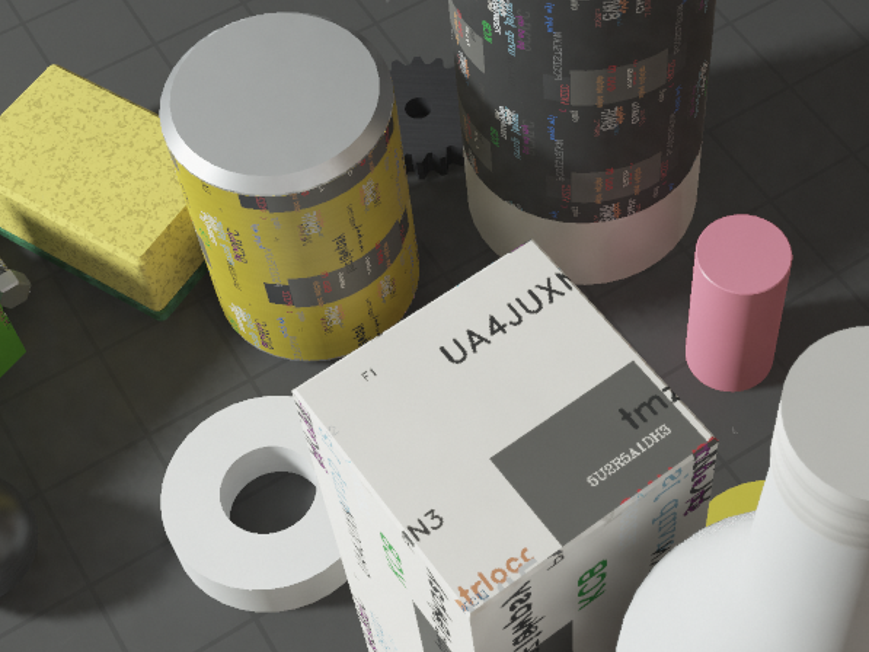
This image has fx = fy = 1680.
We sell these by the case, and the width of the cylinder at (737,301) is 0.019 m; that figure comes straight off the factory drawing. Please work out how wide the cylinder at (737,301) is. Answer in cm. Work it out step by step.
Real size = 1.9 cm (given)
No estimate is needed, so the answer is 1.9 cm.
